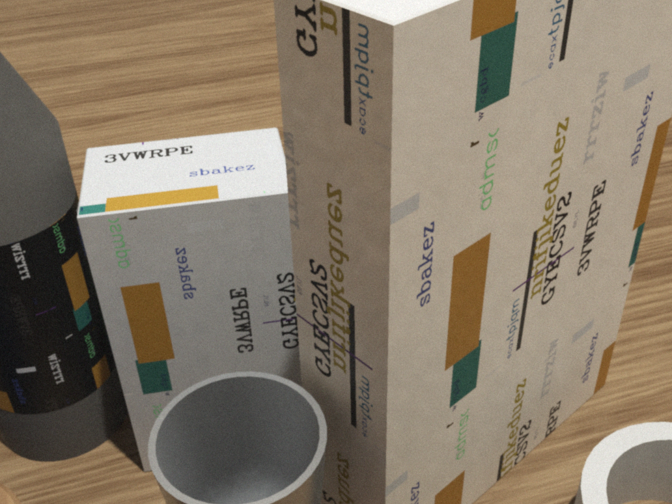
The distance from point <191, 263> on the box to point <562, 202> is 16.7 cm.
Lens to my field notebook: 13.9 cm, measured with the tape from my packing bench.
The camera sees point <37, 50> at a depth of 94 cm.
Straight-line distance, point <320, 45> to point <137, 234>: 14.5 cm.
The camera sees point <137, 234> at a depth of 35.3 cm.
